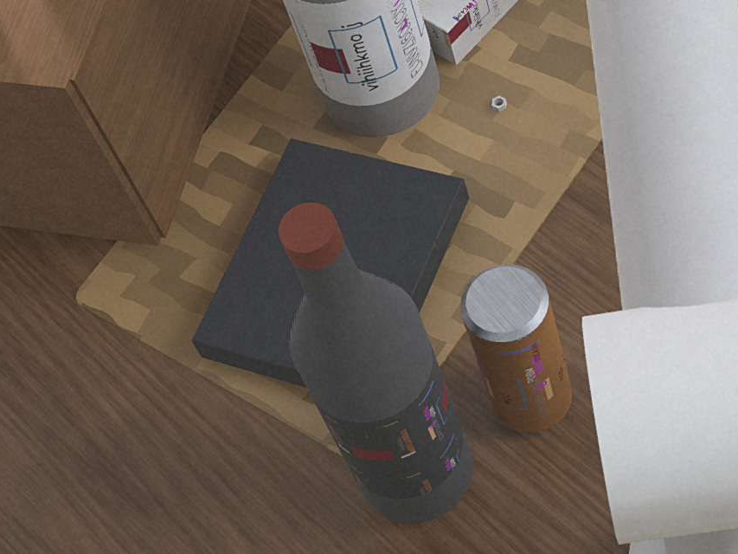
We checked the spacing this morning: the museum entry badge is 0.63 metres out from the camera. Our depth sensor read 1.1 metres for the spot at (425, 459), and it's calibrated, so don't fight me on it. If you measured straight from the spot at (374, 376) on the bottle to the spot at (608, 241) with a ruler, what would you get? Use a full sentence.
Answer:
The spot at (374, 376) on the bottle and the spot at (608, 241) are 0.31 metres apart.
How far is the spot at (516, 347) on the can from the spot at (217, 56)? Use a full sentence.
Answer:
Going straight from the spot at (516, 347) on the can to the spot at (217, 56) covers 0.42 metres.
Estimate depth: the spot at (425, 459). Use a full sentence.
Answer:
The spot at (425, 459) sits 1.1 metres from the camera.
